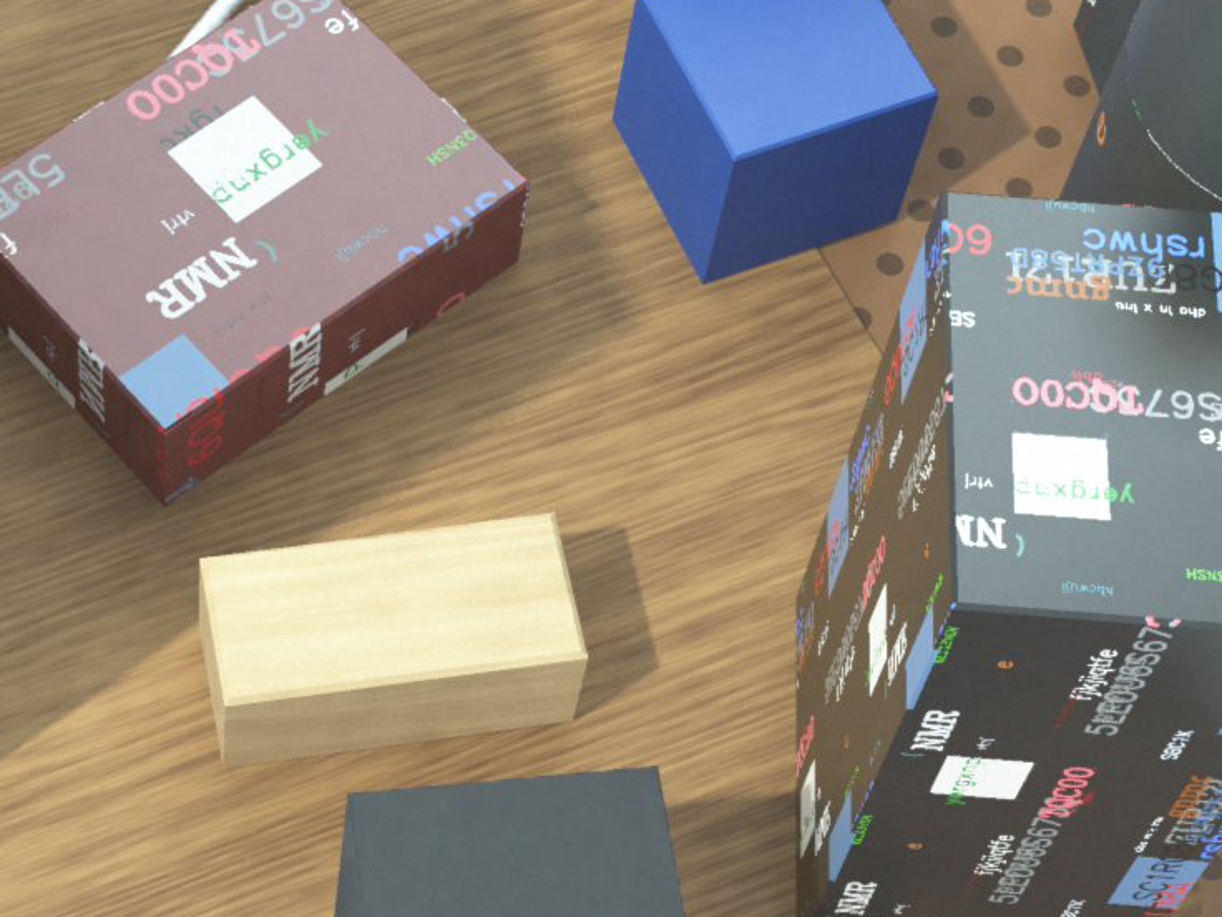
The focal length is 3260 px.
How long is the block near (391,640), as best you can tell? 7cm
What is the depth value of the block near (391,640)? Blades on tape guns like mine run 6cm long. 59cm
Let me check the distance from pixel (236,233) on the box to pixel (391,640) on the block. 9cm
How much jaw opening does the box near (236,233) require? 10cm
